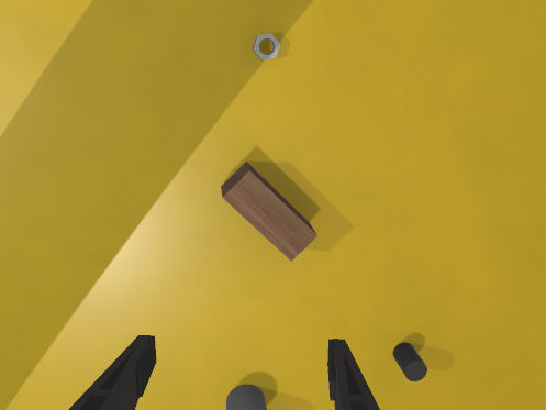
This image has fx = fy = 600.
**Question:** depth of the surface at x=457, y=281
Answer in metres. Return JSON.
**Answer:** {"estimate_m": 0.467}

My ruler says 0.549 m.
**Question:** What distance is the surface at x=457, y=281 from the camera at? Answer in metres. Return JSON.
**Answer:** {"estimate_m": 0.549}

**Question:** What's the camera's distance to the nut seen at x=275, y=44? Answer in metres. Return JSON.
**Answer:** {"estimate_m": 0.467}

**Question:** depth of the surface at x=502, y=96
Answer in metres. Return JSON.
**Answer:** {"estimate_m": 0.509}

